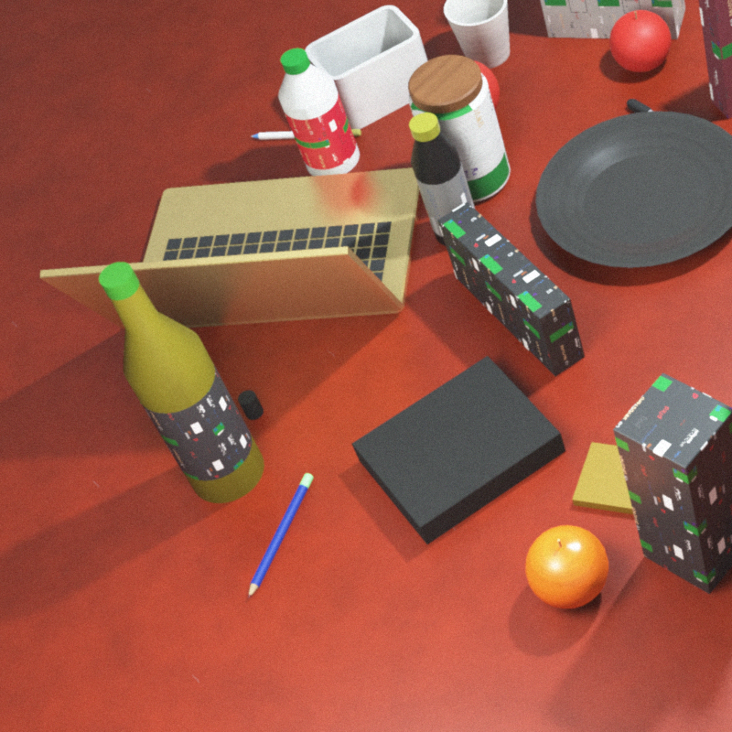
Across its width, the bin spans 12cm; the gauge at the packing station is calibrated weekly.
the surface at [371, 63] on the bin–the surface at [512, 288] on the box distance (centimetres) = 45
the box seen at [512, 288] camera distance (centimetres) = 169
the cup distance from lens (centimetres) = 200
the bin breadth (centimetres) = 12
